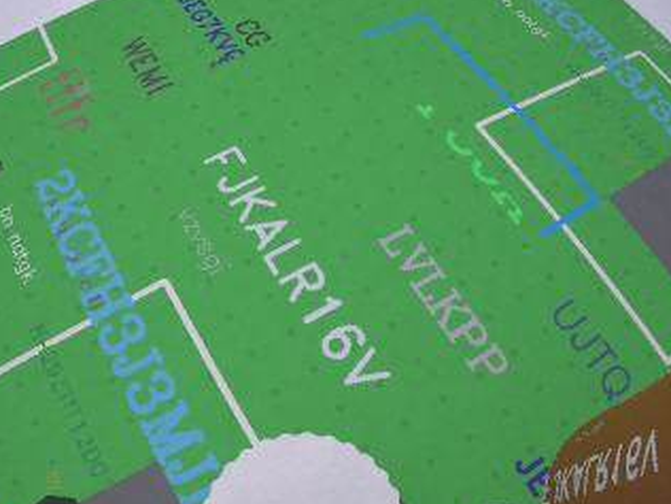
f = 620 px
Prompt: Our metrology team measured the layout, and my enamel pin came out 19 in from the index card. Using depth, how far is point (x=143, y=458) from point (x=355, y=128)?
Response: 5.5 in

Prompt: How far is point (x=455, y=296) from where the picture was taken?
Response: 7.9 in

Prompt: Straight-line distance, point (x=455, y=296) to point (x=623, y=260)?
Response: 2.7 in

